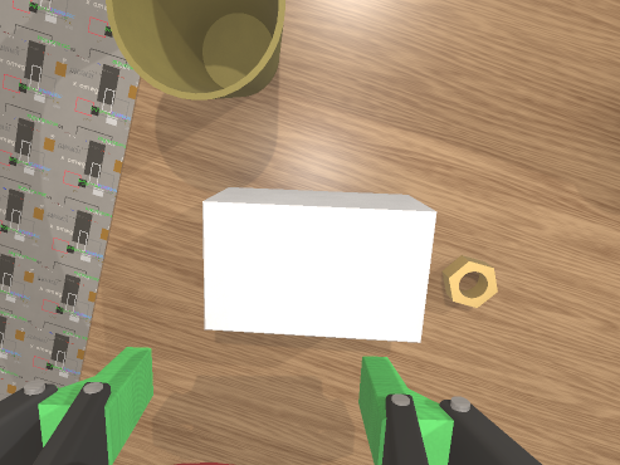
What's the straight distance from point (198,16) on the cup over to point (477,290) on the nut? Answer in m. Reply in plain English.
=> Roughly 0.271 m in a straight line.
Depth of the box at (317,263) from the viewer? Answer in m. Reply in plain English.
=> Maybe 0.244 m.
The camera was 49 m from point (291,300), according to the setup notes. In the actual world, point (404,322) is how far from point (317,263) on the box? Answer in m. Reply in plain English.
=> approx 0.063 m
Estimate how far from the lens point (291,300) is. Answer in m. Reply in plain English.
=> 49 m can't be right. It looks like about 0.25 m.
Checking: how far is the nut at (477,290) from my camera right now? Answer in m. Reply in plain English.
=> 0.32 m or so.
